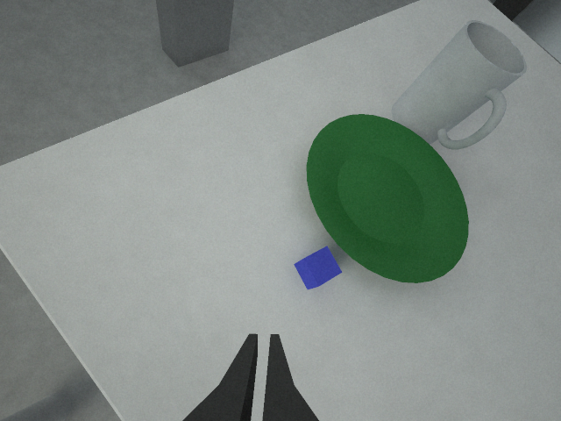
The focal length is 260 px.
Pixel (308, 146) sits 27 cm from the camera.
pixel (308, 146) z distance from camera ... 27 cm
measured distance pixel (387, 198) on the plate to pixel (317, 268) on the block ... 12 cm
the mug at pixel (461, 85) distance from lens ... 25 cm
